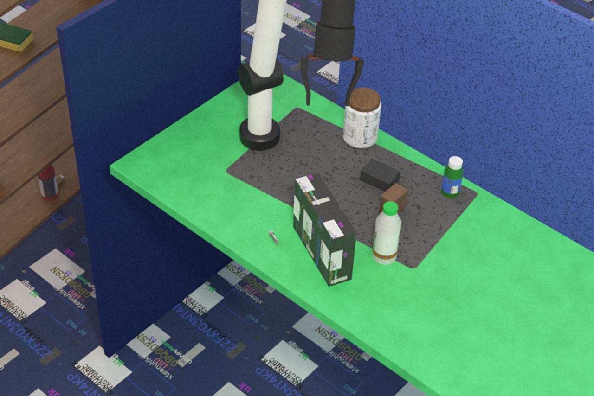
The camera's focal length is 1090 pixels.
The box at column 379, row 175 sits 2.5 m from the camera.
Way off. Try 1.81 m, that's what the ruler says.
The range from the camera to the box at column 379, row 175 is 1.81 m.
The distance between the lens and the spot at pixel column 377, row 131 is 1.88 m.
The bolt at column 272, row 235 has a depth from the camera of 1.73 m.
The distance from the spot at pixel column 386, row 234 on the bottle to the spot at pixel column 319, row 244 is 0.1 m.
